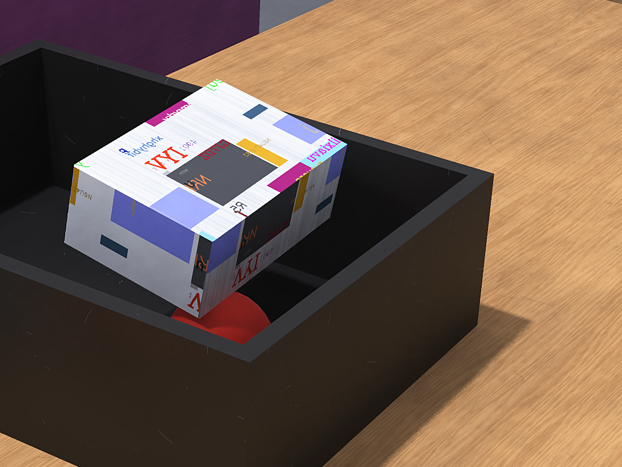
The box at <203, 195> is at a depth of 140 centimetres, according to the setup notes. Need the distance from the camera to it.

140 centimetres

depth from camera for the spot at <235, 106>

152.5 centimetres

